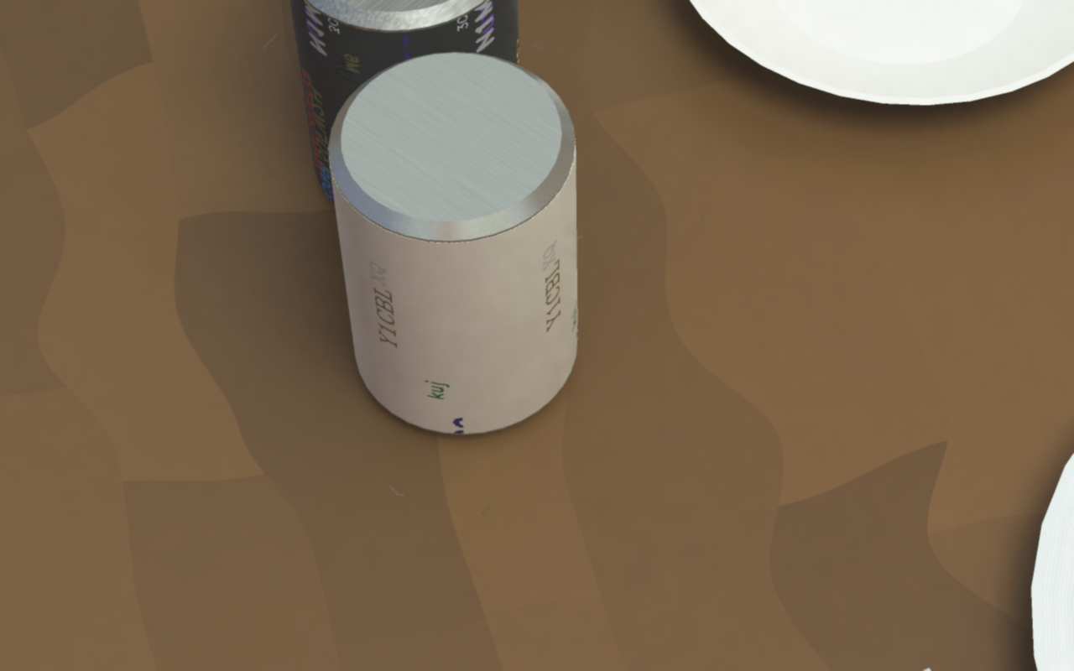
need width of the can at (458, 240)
7.2 cm

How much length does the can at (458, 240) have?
12.6 cm

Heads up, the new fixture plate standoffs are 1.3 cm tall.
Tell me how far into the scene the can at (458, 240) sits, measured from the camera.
72.9 cm

